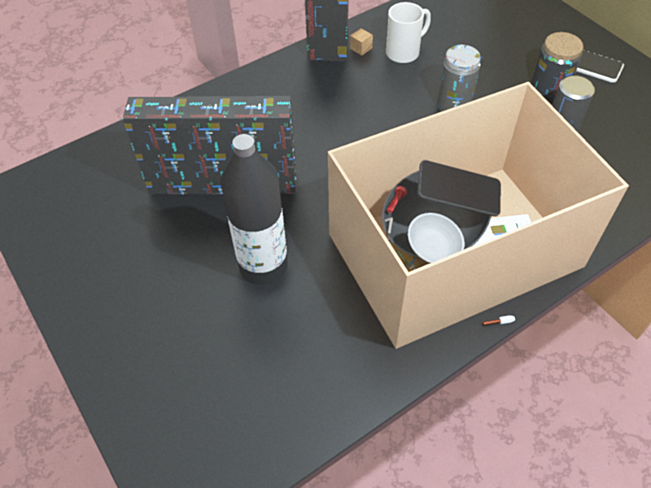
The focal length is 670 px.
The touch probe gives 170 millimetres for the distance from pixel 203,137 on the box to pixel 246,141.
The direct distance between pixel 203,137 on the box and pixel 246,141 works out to 170 millimetres.
